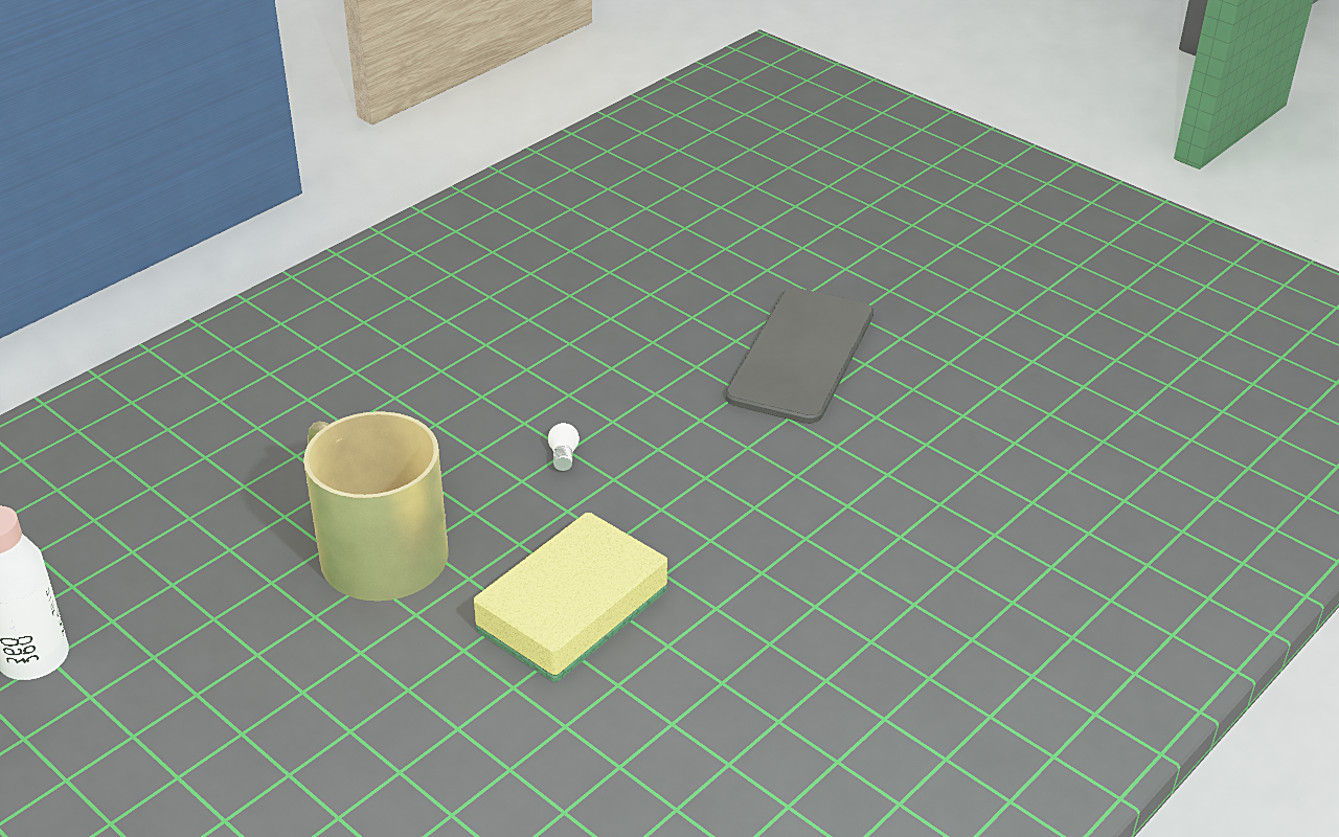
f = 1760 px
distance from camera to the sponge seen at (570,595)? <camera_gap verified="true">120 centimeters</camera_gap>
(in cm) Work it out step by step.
Distance = 120.0 cm (your figure)
There's nothing to calculate: the depth is 120.0 cm.
